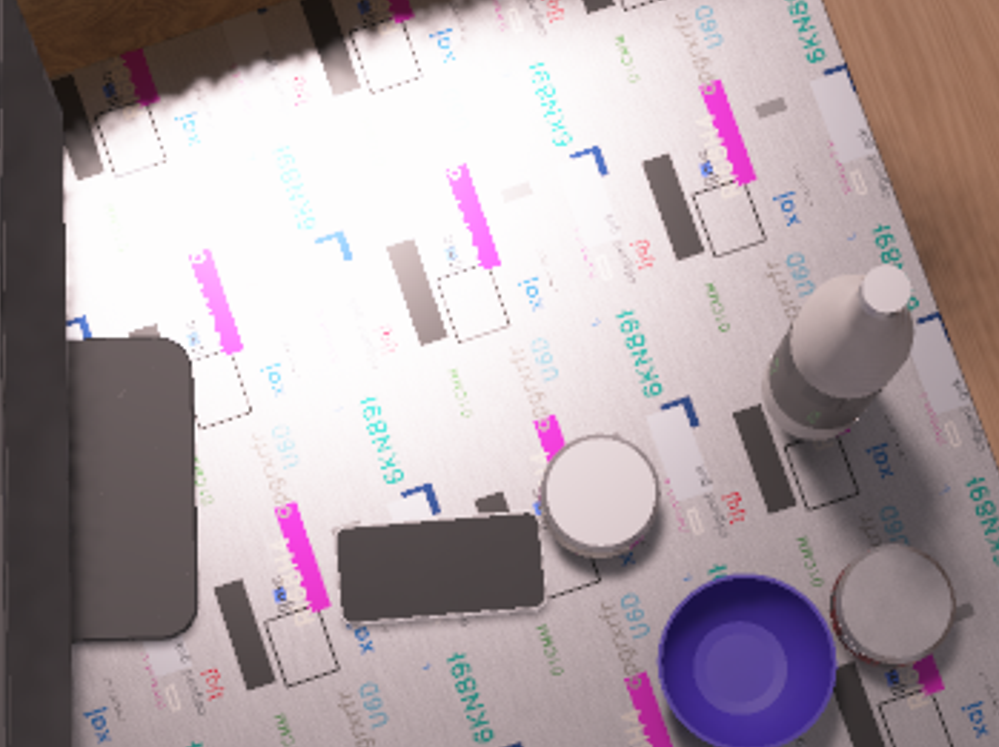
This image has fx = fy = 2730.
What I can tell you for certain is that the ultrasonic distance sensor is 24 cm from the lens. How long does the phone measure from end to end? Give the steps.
Depth ≈ 194.6 cm
Edges: (336, 577), (541, 559)
Span in the image = √((541 − 336)² + (577 − 559)²) = 206 px
Physical span = depth × span in the image / focal length = 194.6 × 206 / 2730 = 14.7 cm
